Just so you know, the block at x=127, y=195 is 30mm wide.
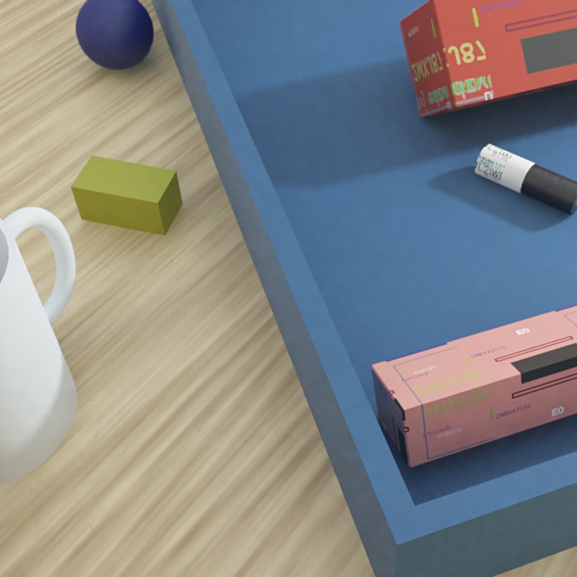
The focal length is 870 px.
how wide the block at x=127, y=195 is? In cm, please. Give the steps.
True size = 3.0 cm (given)
Answer: 3.0 cm
